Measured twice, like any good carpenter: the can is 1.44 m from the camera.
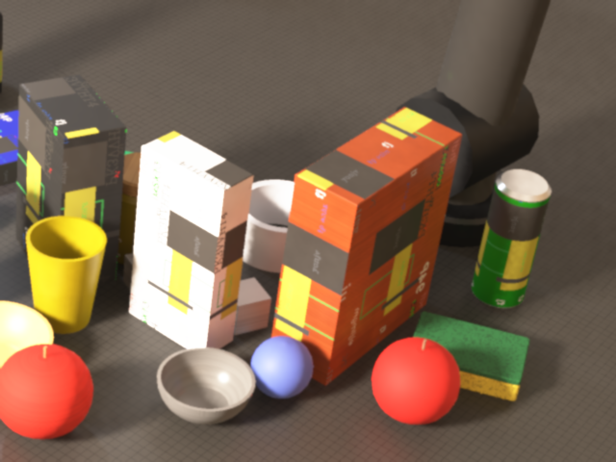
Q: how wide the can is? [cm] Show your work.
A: Depth ≈ 144.0 cm (your figure)
Endpoints: (484, 232), (536, 245)
Size in pixels = √((536 - 484)² + (245 - 232)²) = 54 px
Focal length ≈ 1510 px
Real size = depth × size in pixels / focal length = 144.0 × 54 / 1510 = 5.1 cm
